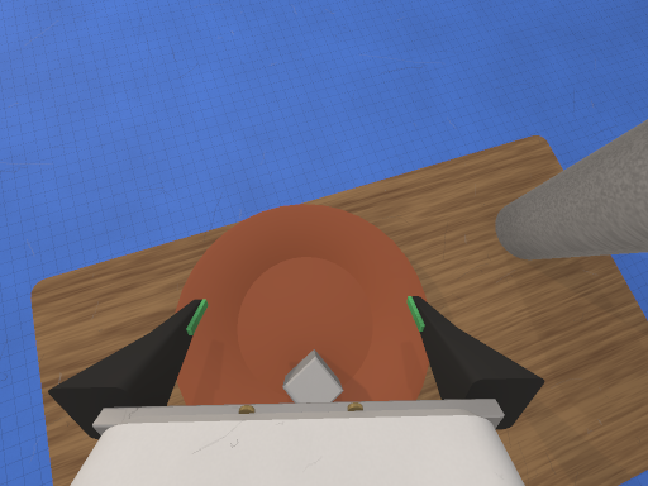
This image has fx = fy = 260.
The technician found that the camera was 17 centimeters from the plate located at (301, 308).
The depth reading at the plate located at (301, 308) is 17 centimeters.
